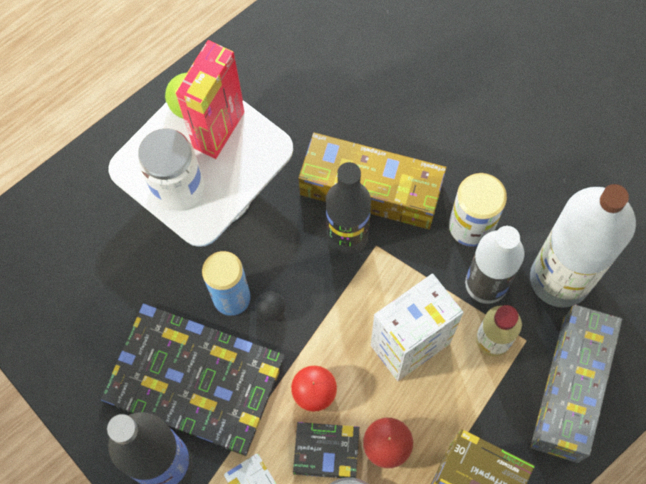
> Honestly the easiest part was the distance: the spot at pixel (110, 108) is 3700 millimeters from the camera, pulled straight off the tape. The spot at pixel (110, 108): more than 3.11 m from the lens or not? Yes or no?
Yes
